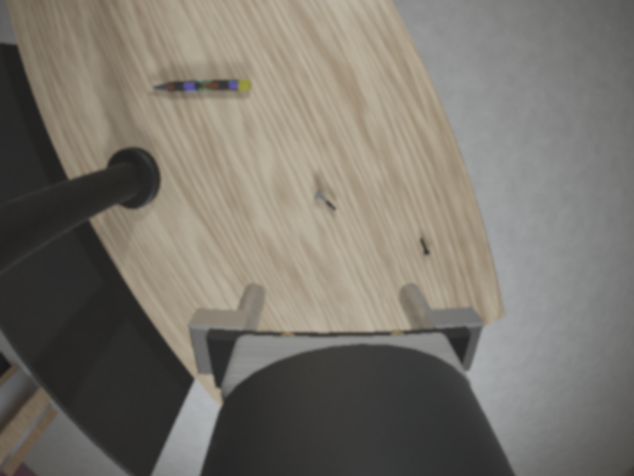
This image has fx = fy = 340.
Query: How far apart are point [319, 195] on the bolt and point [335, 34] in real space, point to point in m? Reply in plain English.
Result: 0.209 meters
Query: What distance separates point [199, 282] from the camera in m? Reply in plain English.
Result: 0.495 meters, roughly.
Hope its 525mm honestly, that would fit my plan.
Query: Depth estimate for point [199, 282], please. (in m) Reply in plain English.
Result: Roughly 0.495 meters.
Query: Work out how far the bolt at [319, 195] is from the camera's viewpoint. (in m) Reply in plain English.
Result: The bolt at [319, 195] sits about 0.43 meters away.
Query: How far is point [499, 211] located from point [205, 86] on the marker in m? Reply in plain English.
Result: About 1.153 meters apart.
